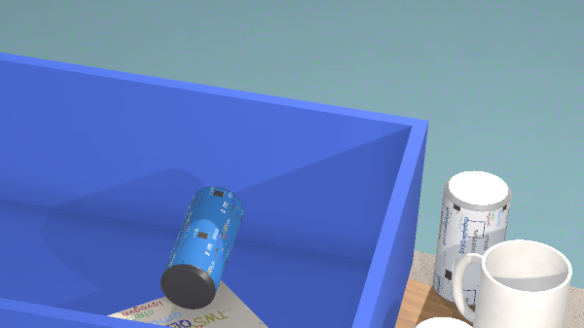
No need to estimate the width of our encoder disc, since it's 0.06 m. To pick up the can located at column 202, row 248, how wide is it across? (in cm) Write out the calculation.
Depth ≈ 221.7 cm
Endpoints: (177, 238), (228, 258)
Apparent size = sqrt((228 - 177)^2 + (258 - 238)^2) = 55 px
Focal length ≈ 2340 px
True size = depth * apparent size / focal length = 221.7 * 55 / 2340 = 5.2 cm
